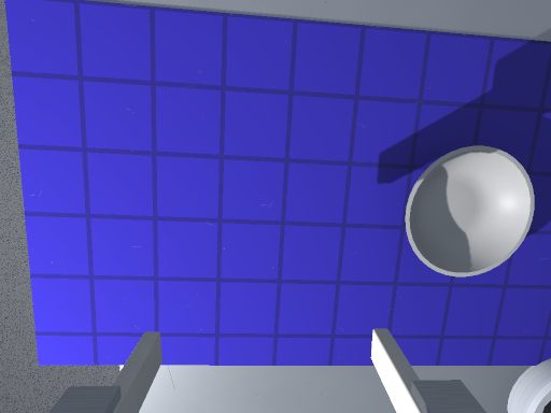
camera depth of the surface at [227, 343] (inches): 10.3
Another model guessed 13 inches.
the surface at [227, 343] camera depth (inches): 10.3
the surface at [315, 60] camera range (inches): 8.9
